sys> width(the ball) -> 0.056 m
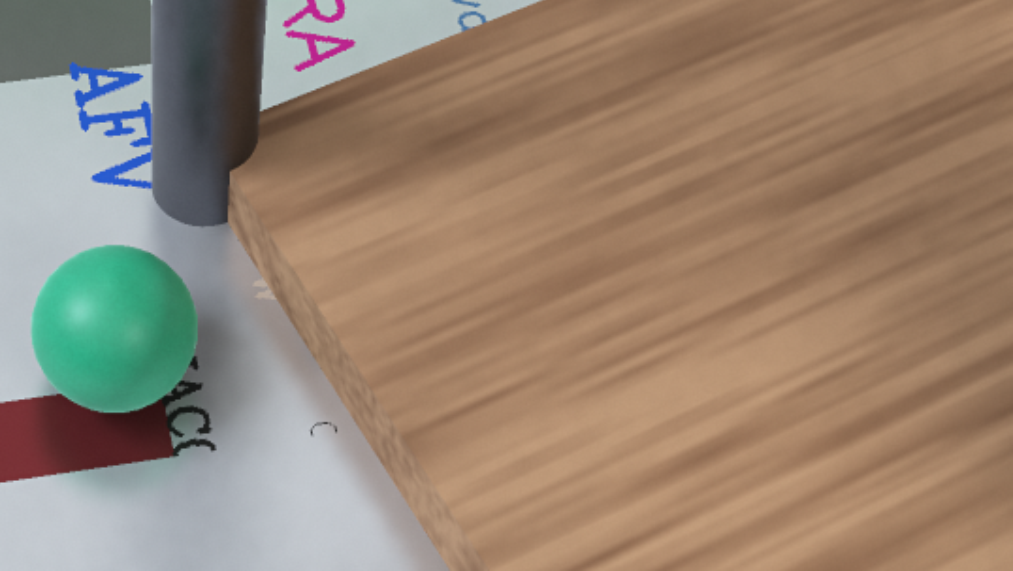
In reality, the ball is 0.056 m wide.
